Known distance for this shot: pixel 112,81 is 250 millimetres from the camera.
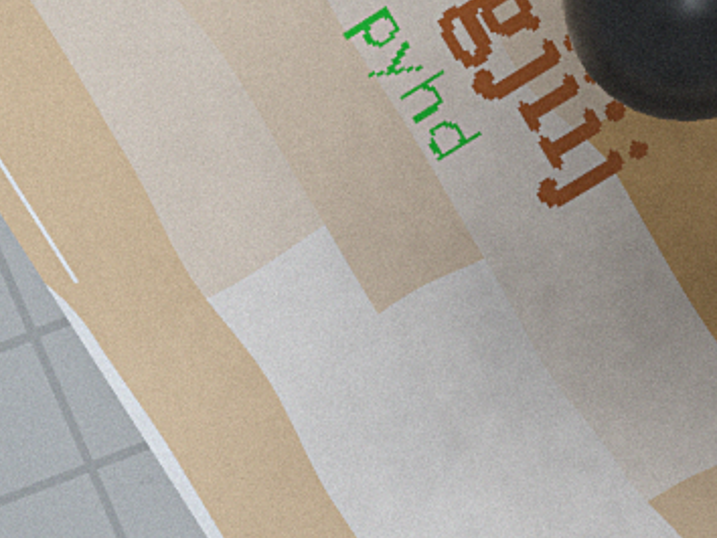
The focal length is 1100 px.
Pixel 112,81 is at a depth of 250 millimetres.
